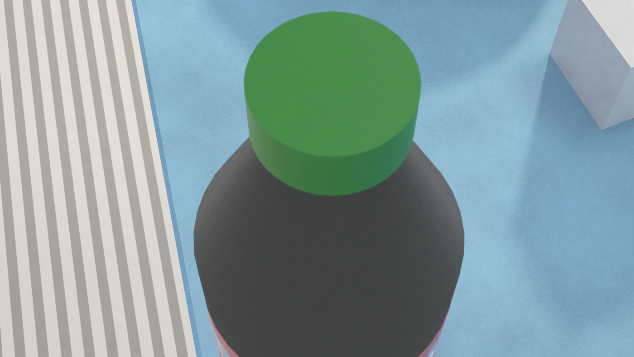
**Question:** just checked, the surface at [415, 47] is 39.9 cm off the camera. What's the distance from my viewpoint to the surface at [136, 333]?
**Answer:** That's 106 cm.

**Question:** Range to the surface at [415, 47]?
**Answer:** The stated value is 39.9 cm.

